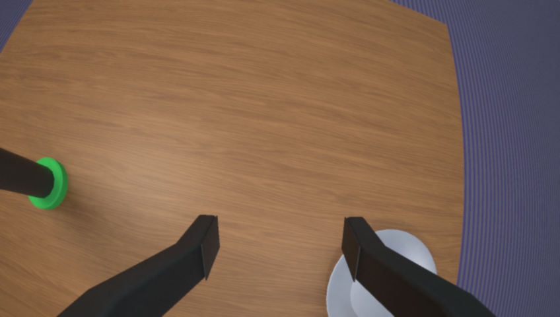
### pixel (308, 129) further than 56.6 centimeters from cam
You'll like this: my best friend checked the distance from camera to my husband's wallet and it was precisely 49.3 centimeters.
Nope

